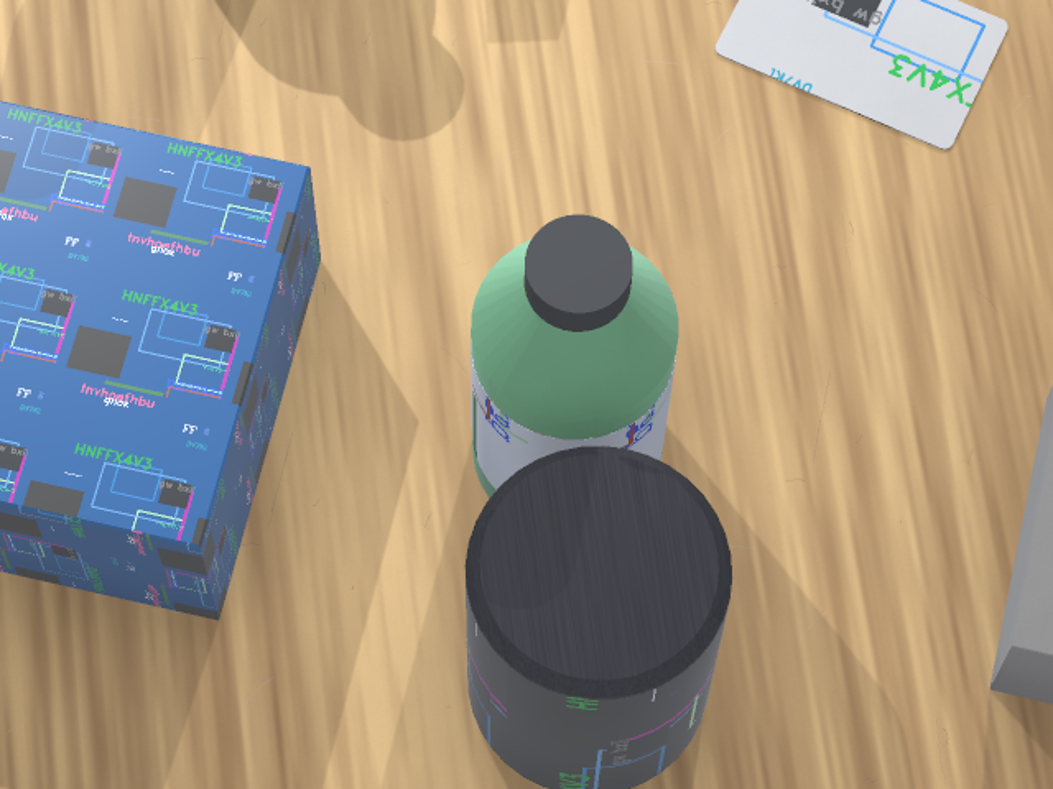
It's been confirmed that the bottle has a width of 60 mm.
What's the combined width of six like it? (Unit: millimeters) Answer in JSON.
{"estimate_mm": 360}
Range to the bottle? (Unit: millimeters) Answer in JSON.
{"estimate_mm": 891}
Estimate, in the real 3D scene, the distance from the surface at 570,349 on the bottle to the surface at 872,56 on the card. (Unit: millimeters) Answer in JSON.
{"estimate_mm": 229}
